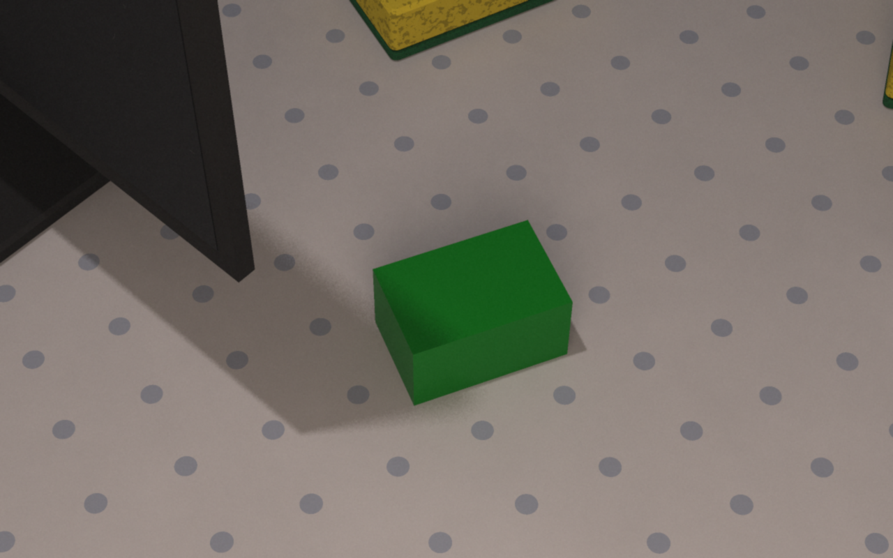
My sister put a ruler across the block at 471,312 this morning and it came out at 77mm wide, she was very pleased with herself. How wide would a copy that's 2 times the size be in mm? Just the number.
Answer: 154
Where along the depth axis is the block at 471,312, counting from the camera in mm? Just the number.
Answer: 700
